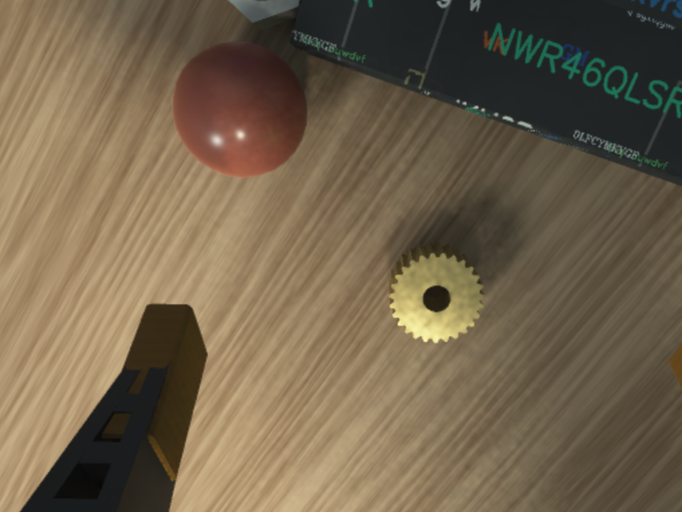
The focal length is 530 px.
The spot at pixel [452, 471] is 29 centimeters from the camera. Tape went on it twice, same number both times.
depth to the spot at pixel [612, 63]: 20 centimeters
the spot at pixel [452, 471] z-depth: 29 centimeters
